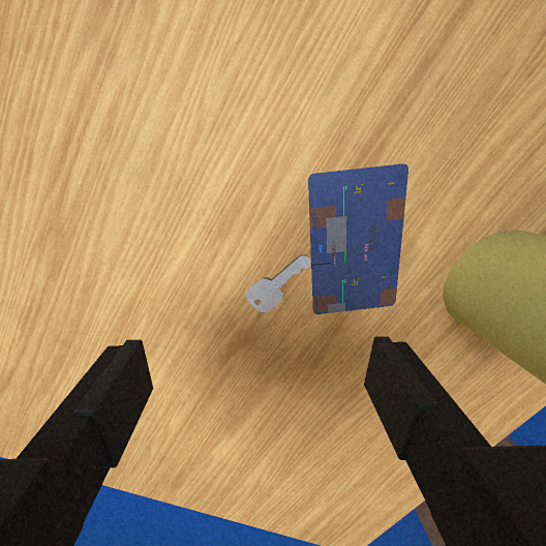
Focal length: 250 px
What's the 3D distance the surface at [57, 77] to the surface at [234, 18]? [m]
0.083 m

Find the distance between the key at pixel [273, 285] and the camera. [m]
0.152 m

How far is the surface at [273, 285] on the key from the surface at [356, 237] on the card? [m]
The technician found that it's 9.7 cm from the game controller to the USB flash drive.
0.056 m

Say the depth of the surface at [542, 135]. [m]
0.136 m

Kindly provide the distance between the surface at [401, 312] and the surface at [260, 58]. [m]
0.164 m

